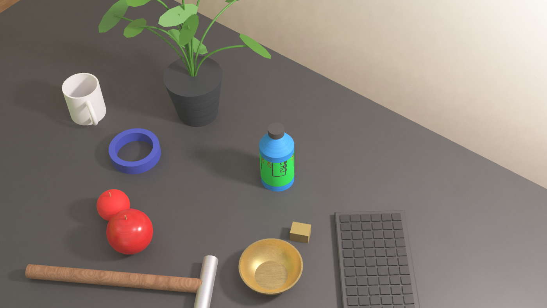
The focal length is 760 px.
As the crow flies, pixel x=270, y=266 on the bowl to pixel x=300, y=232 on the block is 0.08 m.
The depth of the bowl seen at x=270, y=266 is 1.35 m.
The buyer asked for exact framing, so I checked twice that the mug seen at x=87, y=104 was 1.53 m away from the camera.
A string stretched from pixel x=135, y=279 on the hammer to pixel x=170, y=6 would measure 0.77 m.
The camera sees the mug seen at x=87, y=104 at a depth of 1.53 m.
